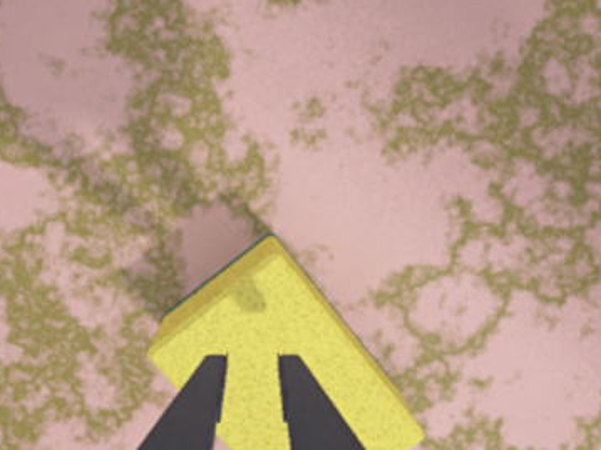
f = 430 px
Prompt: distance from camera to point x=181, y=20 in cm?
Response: 16.2 centimeters

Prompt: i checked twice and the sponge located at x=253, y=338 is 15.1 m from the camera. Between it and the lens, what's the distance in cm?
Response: 15.1 m can't be right. It looks like about 15.1 centimeters.

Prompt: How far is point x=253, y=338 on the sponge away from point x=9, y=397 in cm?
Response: 11.8 centimeters

